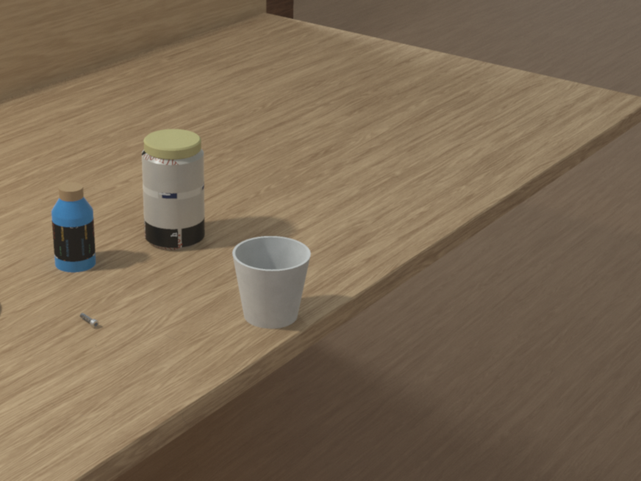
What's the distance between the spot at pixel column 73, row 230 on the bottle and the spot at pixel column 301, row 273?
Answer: 0.31 m
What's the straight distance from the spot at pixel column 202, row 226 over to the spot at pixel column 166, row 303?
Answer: 0.17 m
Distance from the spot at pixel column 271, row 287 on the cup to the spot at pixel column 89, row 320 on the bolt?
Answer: 0.22 m
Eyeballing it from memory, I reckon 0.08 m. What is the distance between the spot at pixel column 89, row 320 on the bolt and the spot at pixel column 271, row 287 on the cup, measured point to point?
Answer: 0.22 m
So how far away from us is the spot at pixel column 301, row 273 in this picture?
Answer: 1.43 m
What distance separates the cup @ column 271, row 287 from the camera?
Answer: 1.42 m
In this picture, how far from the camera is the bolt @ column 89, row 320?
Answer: 1.45 m
